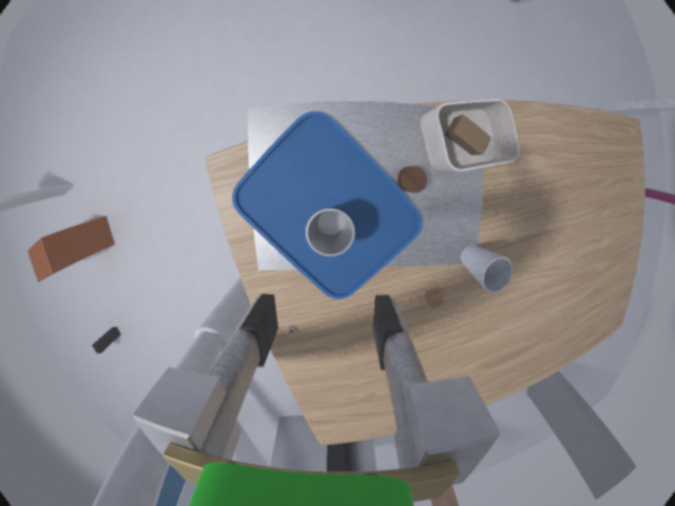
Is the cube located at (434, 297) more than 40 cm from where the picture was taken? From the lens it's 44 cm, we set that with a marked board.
yes
